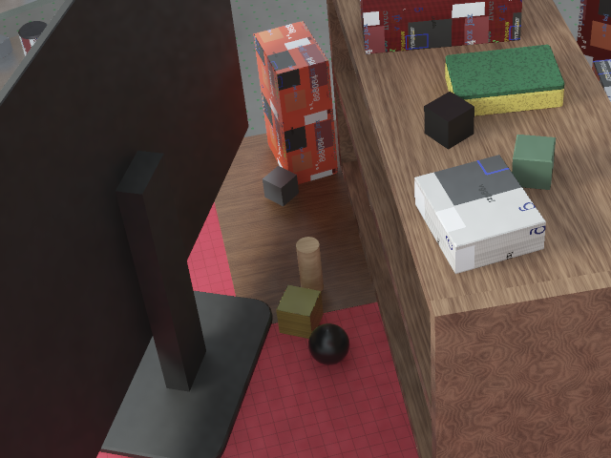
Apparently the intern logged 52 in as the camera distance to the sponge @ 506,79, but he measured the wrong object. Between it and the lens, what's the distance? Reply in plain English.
Maybe 40.5 in.

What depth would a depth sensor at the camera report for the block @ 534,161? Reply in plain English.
37.1 in.

